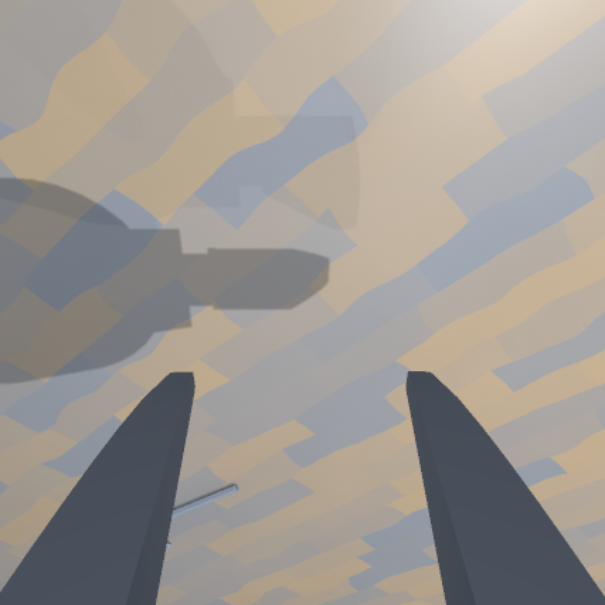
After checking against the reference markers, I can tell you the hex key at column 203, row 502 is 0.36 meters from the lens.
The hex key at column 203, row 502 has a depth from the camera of 0.36 meters.
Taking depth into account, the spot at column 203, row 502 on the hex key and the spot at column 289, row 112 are 0.26 meters apart.
